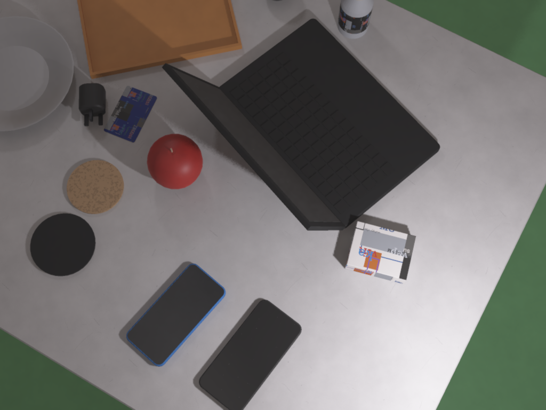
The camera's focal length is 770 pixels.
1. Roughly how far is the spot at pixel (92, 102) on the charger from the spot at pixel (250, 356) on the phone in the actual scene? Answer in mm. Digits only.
454
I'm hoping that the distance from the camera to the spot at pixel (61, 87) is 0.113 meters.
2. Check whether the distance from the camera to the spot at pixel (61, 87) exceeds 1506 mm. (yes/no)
No
